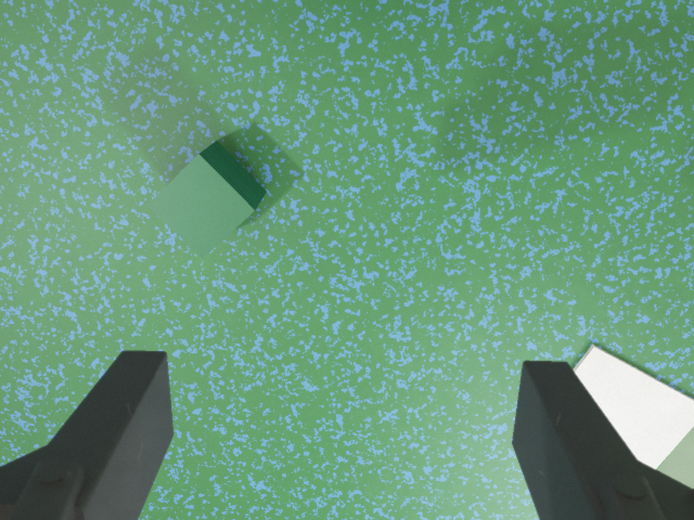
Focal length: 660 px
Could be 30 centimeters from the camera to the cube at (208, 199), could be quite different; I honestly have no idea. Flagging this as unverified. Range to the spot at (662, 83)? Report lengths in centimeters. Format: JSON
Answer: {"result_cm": 23.3}
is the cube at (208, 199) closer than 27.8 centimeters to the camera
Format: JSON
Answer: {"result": true}
